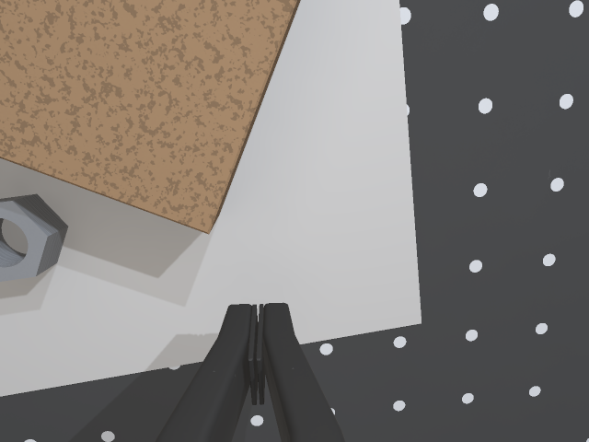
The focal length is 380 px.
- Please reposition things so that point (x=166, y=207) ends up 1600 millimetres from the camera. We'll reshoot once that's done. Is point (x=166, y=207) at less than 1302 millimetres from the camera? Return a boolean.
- True
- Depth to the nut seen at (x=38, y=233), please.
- 151 millimetres.
